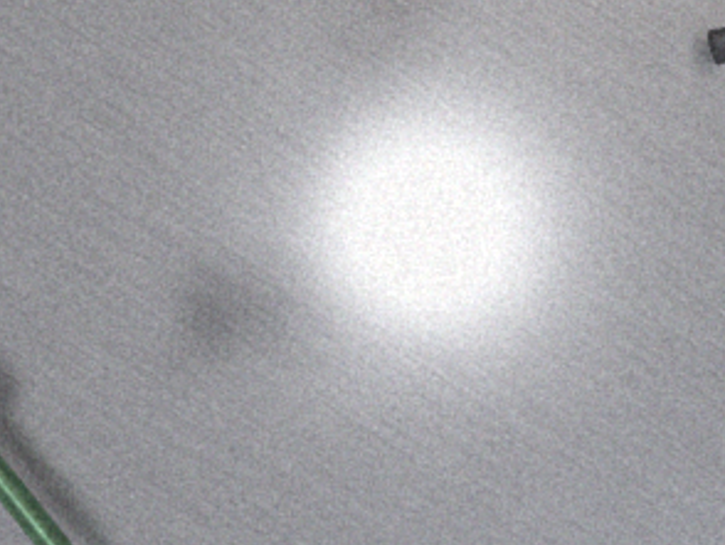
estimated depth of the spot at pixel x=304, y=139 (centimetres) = 21.9
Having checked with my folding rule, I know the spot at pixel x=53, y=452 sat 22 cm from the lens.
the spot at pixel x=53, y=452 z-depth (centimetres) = 22
